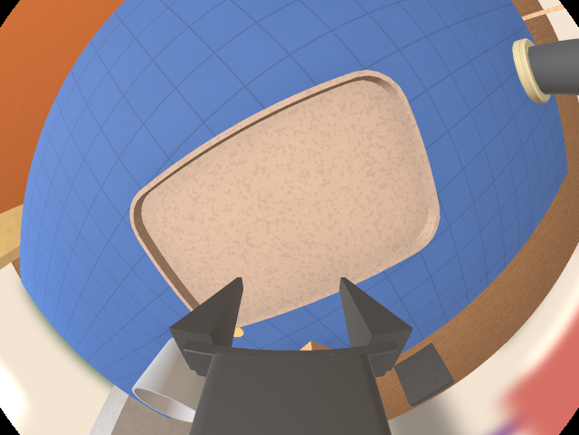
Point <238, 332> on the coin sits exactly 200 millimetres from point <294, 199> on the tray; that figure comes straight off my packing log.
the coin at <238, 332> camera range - 264 millimetres
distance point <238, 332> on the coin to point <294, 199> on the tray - 200 millimetres
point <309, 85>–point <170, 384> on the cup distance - 375 millimetres
